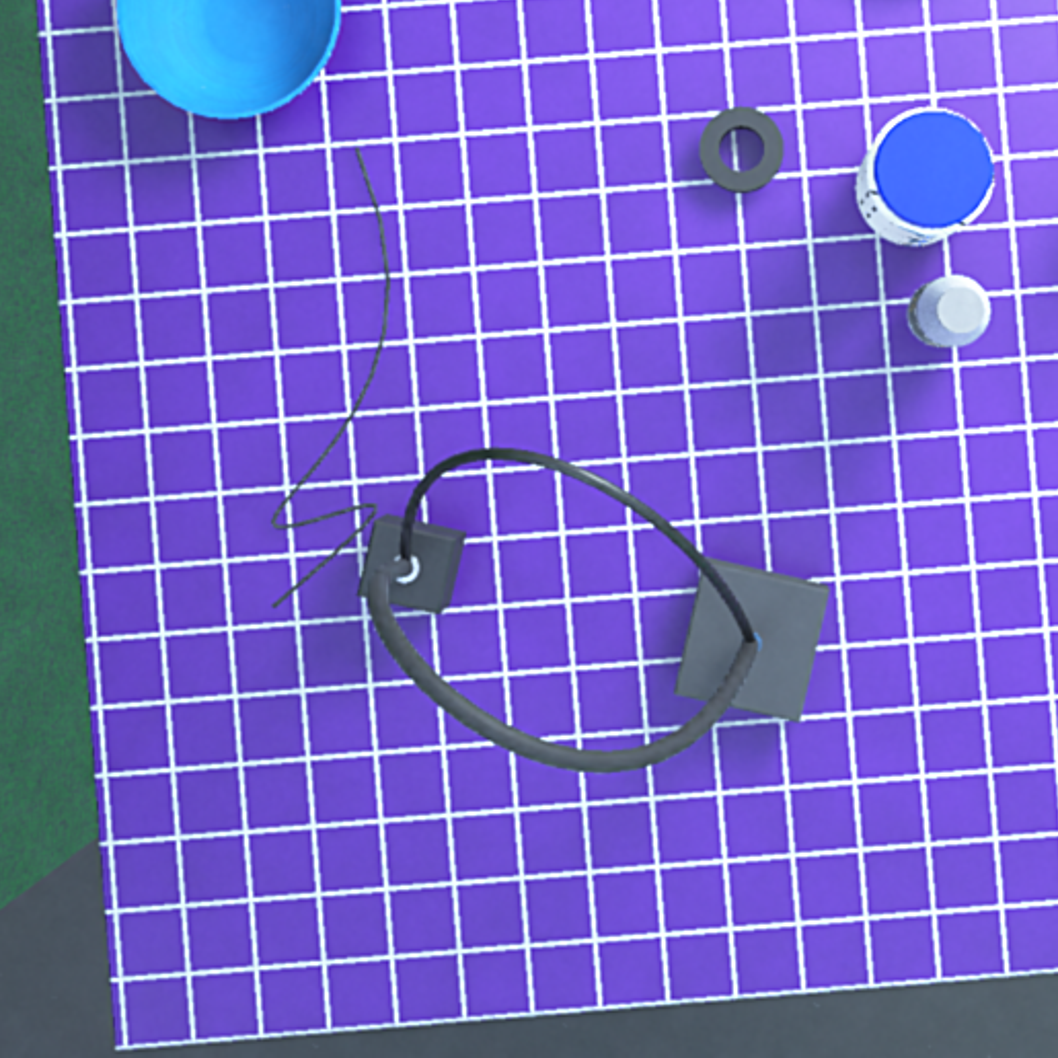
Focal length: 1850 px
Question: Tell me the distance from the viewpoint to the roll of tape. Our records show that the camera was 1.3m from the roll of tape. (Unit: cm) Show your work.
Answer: Distance from the camera ≈ 130.0 cm (from the question)
No estimate is needed, so the answer is 130.0 cm.
